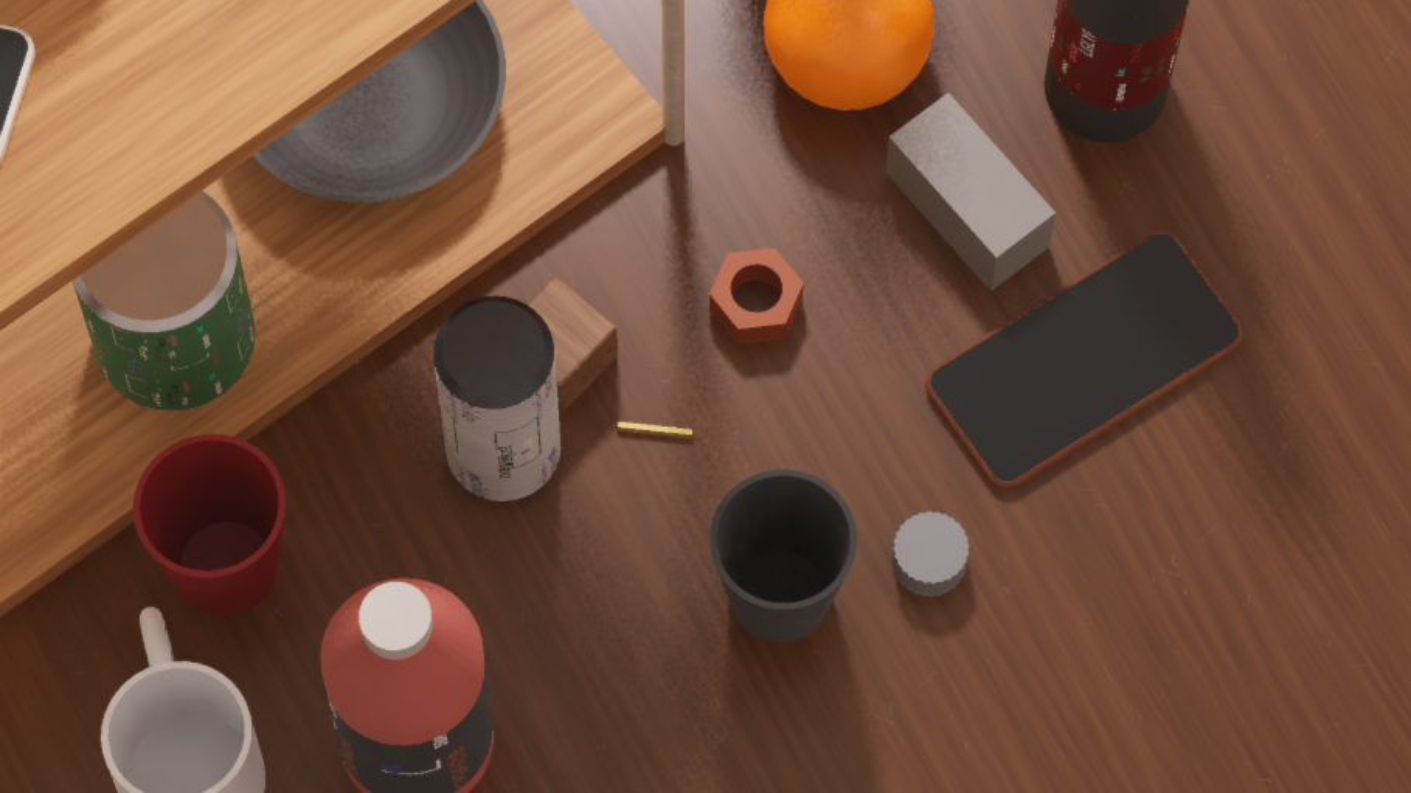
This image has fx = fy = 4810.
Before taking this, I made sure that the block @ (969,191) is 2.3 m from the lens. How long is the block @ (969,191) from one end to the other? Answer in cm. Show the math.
Distance from the camera ~ 230.0 cm (given)
Endpoints: (909, 123), (1029, 259)
Apparent size = sqrt((1029 - 909)**2 + (259 - 123)**2) = 181 px
Real size = distance from the camera * apparent size / focal length = 230.0 * 181 / 4810 = 8.7 cm
